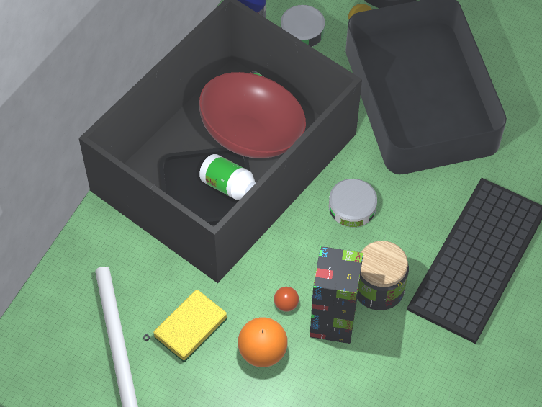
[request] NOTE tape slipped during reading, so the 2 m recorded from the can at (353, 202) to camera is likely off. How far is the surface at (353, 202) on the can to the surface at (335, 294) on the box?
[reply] 0.29 m.
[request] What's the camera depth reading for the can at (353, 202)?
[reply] 2.31 m.
